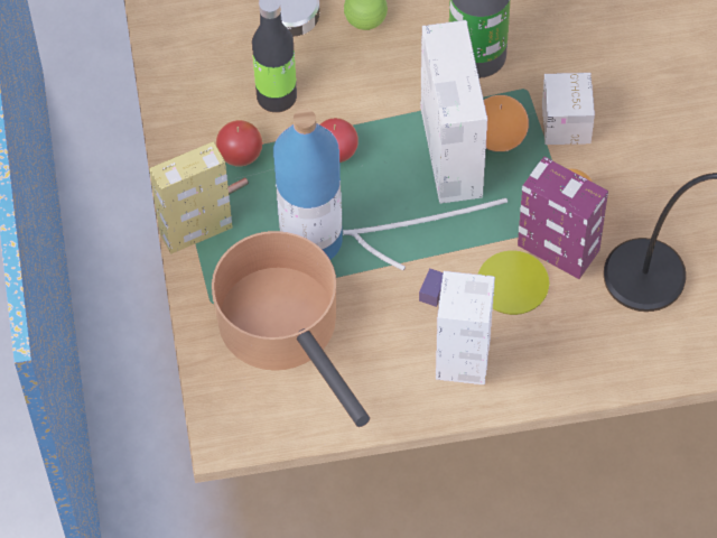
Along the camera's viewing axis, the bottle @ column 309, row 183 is 10.7 feet out.
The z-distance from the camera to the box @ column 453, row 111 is 10.9 feet.
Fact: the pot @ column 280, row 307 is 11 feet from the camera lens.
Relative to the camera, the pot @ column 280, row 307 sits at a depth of 11 feet.
